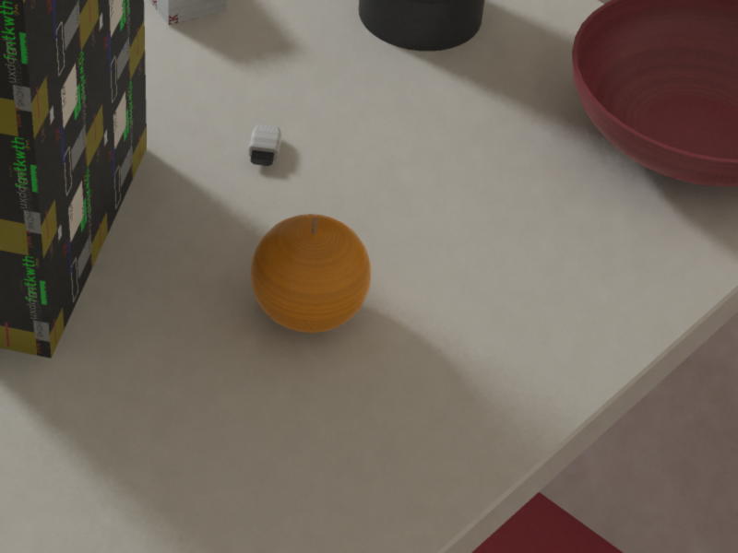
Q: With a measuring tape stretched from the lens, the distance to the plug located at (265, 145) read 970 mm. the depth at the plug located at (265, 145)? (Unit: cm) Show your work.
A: Depth ≈ 97.0 cm (given)
No estimate is needed, so the answer is 97.0 cm.
